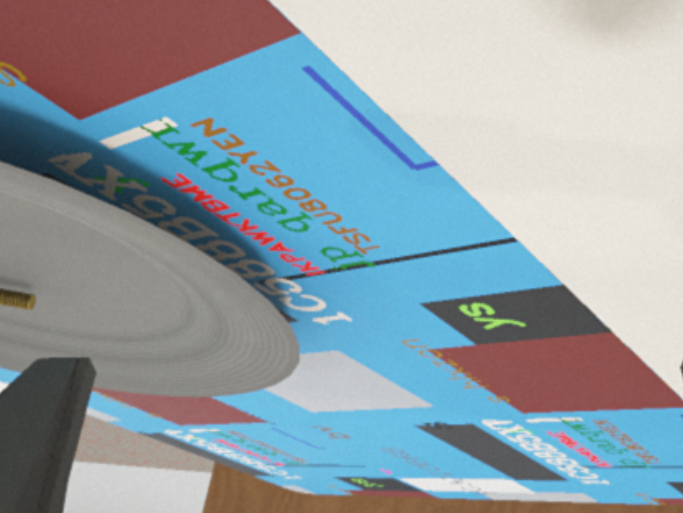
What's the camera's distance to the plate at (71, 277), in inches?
Approximately 11.7 inches

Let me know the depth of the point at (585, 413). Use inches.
Approximately 13.4 inches

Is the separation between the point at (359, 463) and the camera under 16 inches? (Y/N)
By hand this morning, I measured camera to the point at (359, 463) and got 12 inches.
Y

